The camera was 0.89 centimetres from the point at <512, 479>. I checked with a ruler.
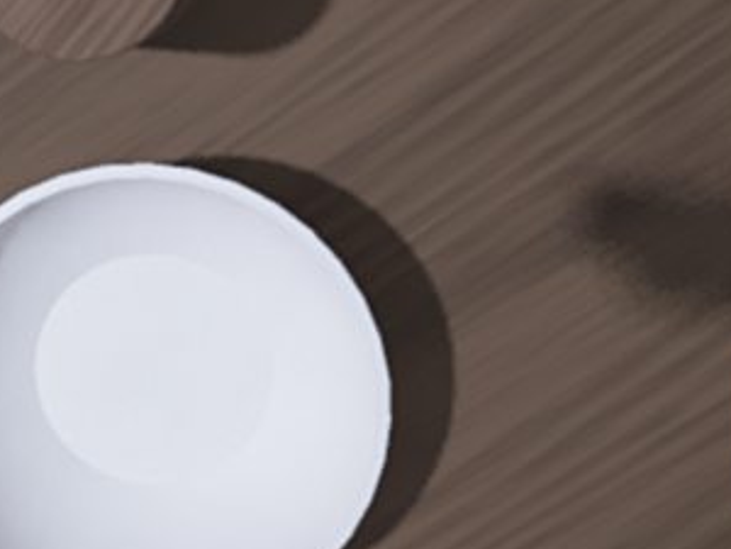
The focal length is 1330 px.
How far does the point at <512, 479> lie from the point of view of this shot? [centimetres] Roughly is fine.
Roughly 37 centimetres. The 0.89 centimetres figure must have the wrong number or unit.
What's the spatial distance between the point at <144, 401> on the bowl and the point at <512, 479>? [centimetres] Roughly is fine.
10 centimetres
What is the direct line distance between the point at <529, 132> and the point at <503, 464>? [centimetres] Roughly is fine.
9 centimetres
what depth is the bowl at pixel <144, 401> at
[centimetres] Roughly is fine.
36 centimetres
